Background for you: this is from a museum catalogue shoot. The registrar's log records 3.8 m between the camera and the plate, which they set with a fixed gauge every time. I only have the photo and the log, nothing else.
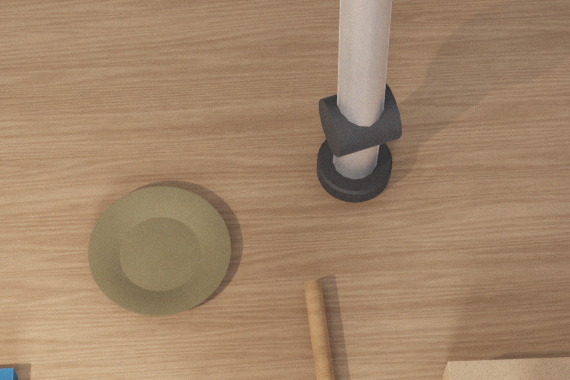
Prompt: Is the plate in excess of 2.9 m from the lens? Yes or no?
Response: yes

